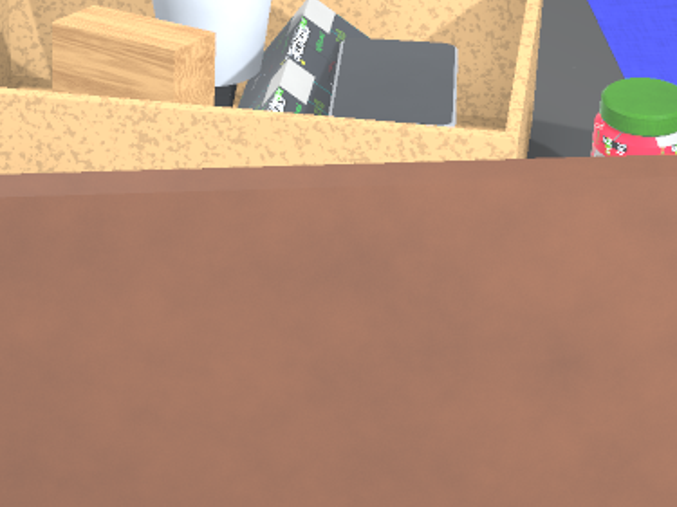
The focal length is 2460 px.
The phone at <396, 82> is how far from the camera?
1557 mm.
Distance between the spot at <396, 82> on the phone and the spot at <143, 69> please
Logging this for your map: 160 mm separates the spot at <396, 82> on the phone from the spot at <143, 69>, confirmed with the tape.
160 mm.
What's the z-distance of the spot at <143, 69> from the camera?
1556 mm.
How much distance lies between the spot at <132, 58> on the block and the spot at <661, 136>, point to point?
334 mm.
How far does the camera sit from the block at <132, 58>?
1558 mm.
